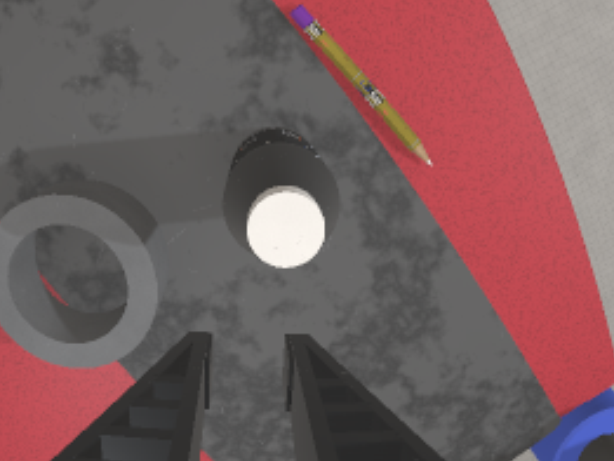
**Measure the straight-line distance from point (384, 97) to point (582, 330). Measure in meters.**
0.237 m

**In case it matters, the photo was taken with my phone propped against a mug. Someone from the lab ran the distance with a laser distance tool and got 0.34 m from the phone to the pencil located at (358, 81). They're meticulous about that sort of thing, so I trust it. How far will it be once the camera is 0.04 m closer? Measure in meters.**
0.3 m

